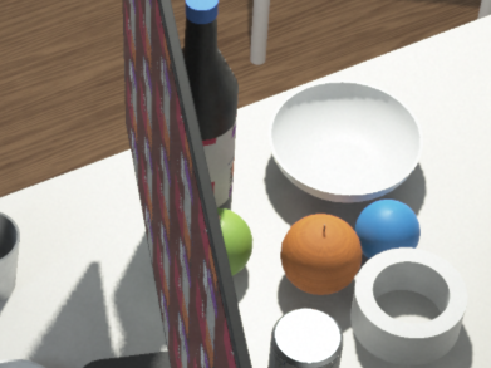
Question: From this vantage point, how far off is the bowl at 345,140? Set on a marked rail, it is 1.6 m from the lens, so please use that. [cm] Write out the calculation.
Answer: Distance = 160.0 cm (from the question)
No estimate is needed, so the answer is 160.0 cm.
